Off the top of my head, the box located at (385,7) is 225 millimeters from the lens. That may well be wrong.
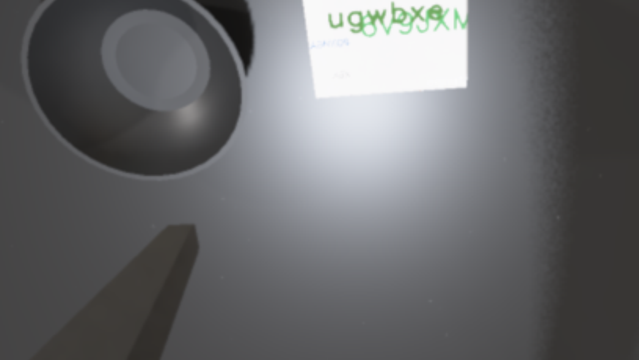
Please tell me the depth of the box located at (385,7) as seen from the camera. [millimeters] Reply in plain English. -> Seen from the camera, the box located at (385,7) lies at a depth of 263 millimeters.
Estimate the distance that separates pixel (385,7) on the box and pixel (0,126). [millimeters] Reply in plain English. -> The distance from pixel (385,7) on the box to pixel (0,126) is 266 millimeters.
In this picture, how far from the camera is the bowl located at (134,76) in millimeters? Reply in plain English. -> The camera sees the bowl located at (134,76) at a depth of 367 millimeters.
